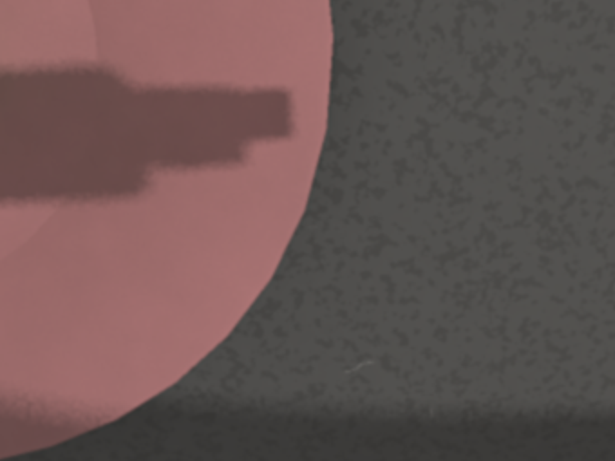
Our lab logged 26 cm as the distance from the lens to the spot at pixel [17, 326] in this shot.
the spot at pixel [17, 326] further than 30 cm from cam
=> No
